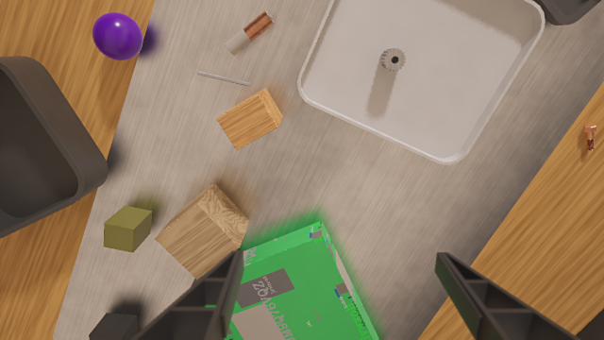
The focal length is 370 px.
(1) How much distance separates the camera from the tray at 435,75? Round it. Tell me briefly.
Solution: Estimated at 0.37 m.
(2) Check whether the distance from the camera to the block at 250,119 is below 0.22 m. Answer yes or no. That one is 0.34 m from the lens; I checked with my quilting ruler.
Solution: no
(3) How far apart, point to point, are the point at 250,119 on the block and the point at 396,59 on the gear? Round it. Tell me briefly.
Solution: I get 0.15 m.
